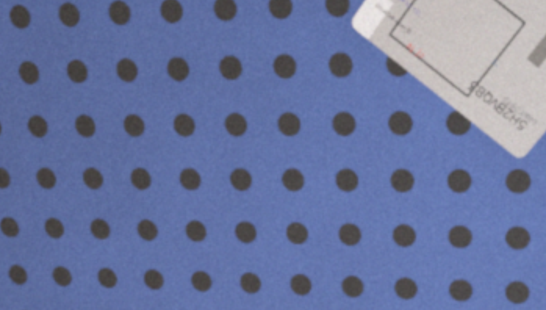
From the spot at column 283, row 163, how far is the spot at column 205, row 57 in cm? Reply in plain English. Roughly 5.4 centimeters in a straight line.
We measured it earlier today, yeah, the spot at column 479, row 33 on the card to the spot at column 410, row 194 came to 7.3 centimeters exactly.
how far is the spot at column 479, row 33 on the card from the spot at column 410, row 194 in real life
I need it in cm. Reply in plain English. No need to estimate: it's 7.3 centimeters.
